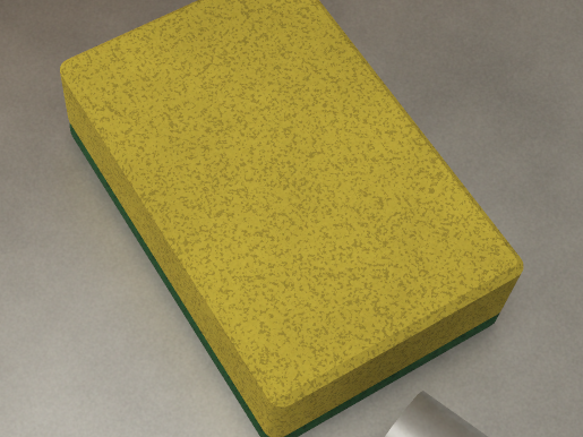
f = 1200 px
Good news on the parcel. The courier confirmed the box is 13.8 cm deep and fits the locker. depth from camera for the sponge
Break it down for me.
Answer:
Physical span: about 7.4 cm
Opposite edges: (156, 269), (407, 112)
Span in the image = sqrt((407 - 156)^2 + (269 - 112)^2) = 296 px
Depth = focal length * physical span / span in the image = 1200 * 7.4 / 296 = 30.0 cm
